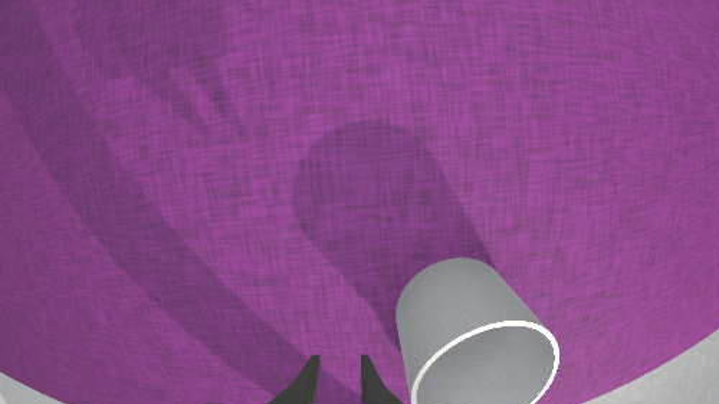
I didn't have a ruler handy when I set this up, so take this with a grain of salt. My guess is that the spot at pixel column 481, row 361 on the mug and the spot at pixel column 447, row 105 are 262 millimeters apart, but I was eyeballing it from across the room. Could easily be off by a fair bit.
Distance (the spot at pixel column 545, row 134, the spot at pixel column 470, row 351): 184 millimeters.
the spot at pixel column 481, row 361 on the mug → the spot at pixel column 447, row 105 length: 197 millimeters.
